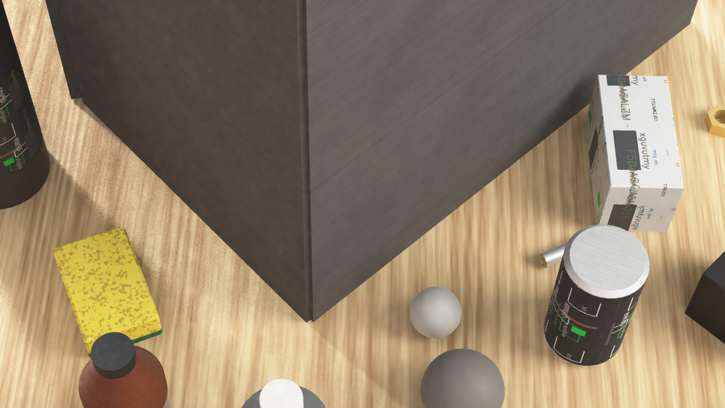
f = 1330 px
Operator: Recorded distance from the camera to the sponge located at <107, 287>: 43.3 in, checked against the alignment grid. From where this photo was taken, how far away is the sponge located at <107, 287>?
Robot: 43.3 in
